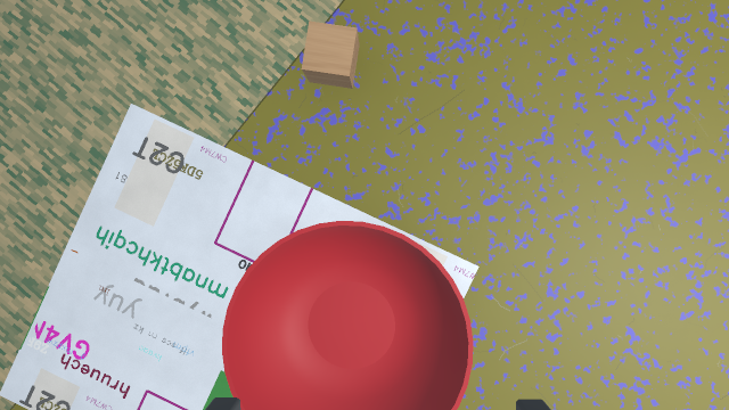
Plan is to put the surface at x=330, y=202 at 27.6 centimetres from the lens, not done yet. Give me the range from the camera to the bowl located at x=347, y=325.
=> Roughly 33.5 centimetres.
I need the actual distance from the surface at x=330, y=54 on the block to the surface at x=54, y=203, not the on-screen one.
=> Roughly 120.5 centimetres.
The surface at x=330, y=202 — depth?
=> Roughly 33.9 centimetres.
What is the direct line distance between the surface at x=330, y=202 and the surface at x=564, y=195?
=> Roughly 17.3 centimetres.
